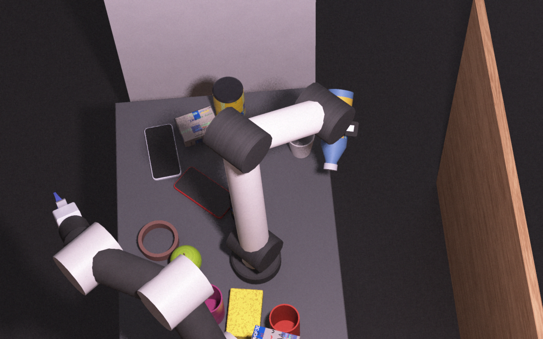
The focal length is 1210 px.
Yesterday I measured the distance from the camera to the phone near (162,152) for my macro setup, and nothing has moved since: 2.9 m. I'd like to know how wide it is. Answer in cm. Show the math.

Depth = 290.0 cm, as given
Opposite edges: (148, 154), (176, 149)
Size in the image = sqrt((176 - 148)**2 + (154 - 149)**2) = 28 px
Actual size = depth * size in the image / focal length = 290.0 * 28 / 1210 = 6.7 cm
